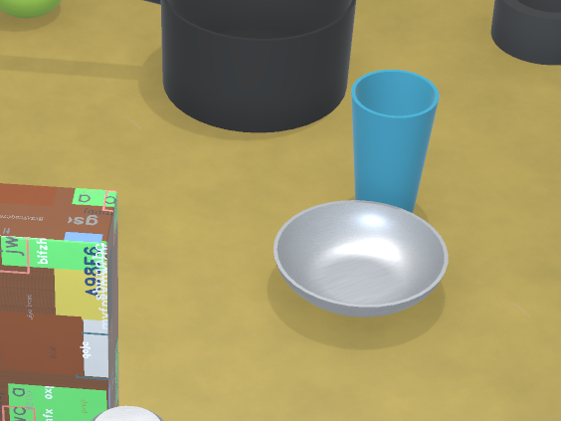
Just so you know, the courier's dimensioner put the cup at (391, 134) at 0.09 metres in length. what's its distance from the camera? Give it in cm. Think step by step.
Actual size ≈ 9.0 cm (given)
Endpoints: (371, 200), (400, 70)
Apparent size = sqrt((400 - 371)^2 + (200 - 70)^2) = 133 px
Focal length ≈ 2110 px
Distance = focal length * actual size / apparent size = 2110 * 9.0 / 133 = 142.8 cm
